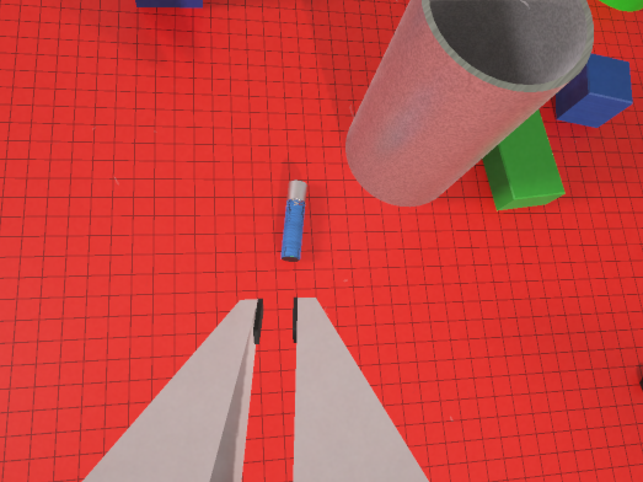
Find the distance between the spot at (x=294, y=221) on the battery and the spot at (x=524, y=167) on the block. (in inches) 5.5
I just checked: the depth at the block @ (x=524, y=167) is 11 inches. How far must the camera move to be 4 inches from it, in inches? 7
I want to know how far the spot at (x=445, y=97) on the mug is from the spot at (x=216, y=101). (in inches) 5.7
